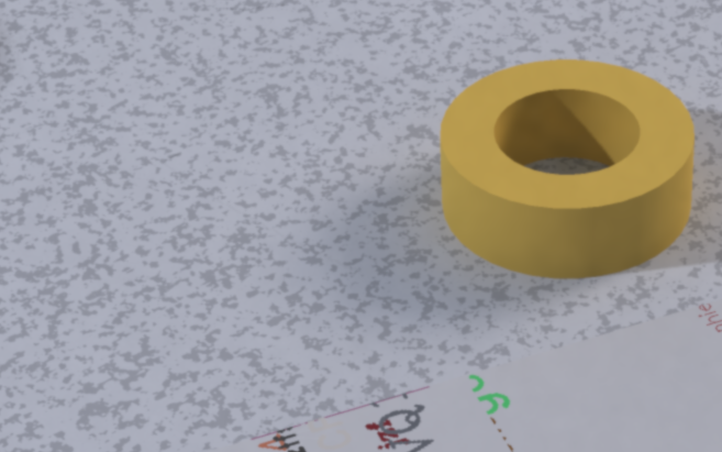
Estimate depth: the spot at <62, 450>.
18.8 inches
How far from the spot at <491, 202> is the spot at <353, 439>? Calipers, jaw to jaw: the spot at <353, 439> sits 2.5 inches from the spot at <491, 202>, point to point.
2.5 inches
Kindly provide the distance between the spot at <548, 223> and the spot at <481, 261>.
0.8 inches
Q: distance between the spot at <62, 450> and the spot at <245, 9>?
6.3 inches
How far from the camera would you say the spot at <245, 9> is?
23.5 inches
